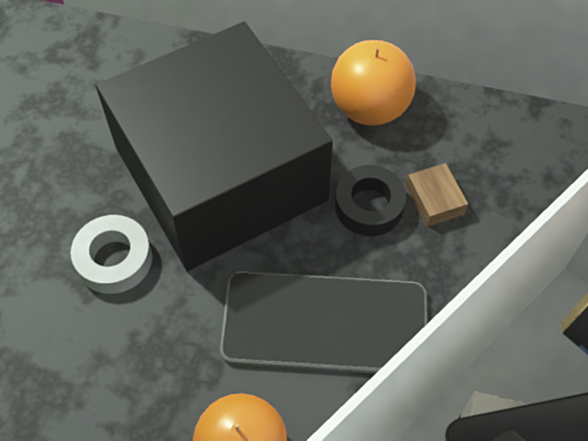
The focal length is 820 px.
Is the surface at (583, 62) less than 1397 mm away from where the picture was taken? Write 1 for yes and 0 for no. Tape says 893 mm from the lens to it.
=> 1
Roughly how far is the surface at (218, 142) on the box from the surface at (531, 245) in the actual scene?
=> Approximately 206 mm
